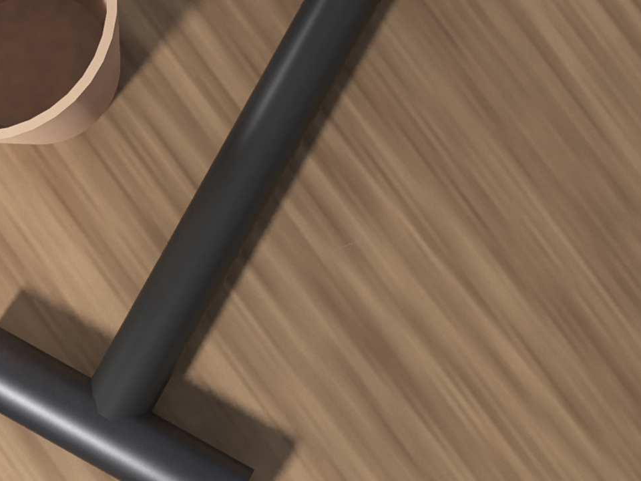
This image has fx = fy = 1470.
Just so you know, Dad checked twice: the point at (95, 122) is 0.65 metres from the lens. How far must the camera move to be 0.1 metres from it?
0.55 metres

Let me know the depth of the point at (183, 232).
roughly 0.62 metres

